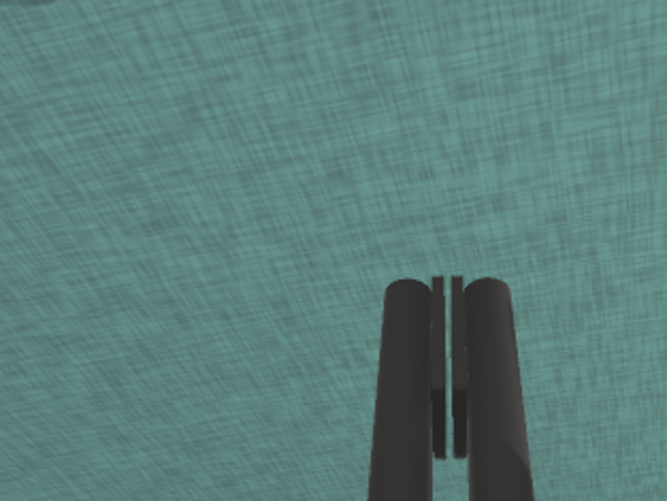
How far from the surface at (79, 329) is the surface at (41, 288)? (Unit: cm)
Estimated: 3 cm.

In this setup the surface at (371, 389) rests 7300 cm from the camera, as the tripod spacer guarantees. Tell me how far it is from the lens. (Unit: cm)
Roughly 37.8 cm. The 7300 cm figure must have the wrong number or unit.

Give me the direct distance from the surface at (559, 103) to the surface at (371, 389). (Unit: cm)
Estimated: 19.8 cm.

